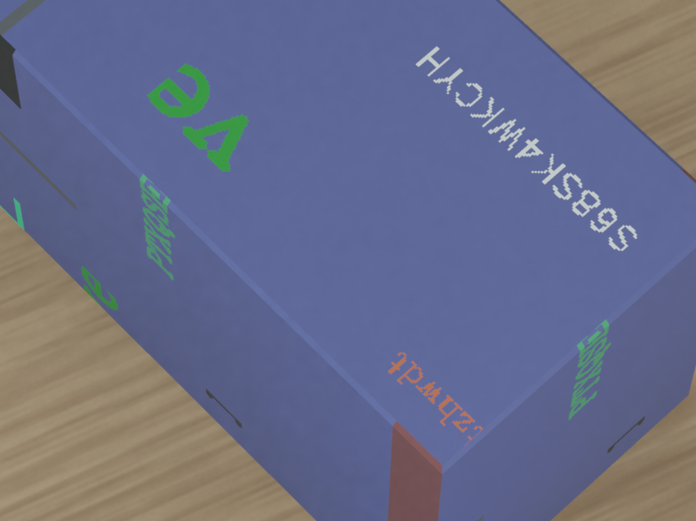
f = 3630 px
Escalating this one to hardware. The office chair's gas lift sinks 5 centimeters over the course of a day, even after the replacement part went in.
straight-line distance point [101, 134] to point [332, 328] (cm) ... 5
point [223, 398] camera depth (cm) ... 61
